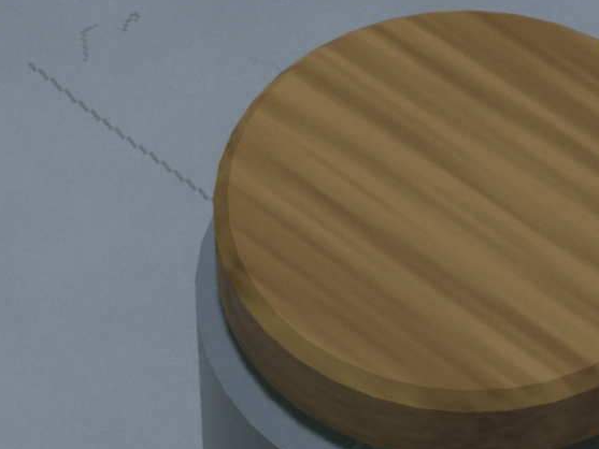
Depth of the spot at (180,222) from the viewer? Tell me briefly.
The depth of the spot at (180,222) is 69.9 centimetres.

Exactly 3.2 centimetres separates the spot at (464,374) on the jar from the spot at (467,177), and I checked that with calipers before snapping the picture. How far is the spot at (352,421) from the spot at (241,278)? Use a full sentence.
Measured point to point, the spot at (352,421) and the spot at (241,278) are 2.4 centimetres apart.

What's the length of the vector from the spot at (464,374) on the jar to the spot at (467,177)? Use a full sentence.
The vector from the spot at (464,374) on the jar to the spot at (467,177) has a length of 3.2 centimetres.

